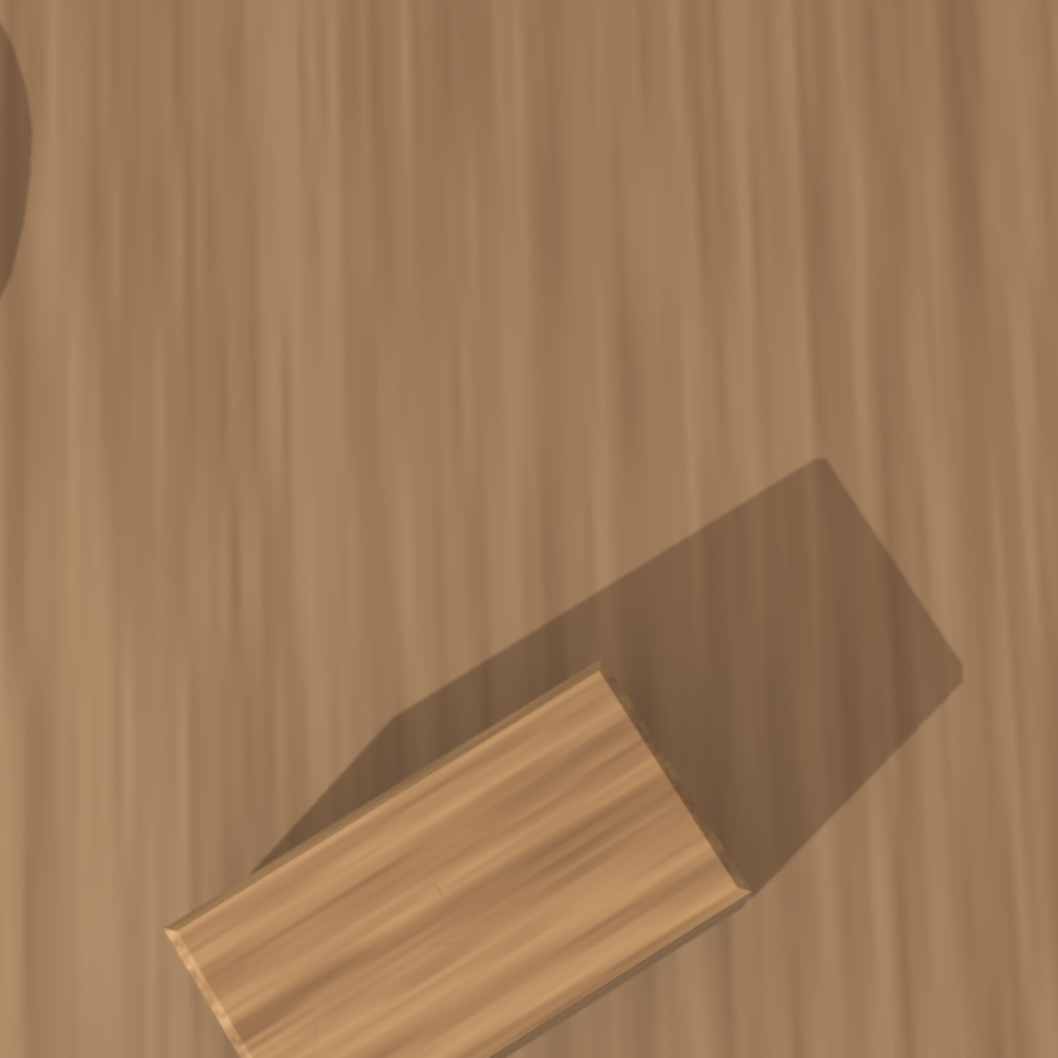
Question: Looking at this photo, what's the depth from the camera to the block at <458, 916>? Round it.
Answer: Around 38 cm.

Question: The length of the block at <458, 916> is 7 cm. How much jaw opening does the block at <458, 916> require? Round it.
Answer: 4 cm

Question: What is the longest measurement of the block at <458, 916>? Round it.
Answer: I'll go with the given 7 cm.

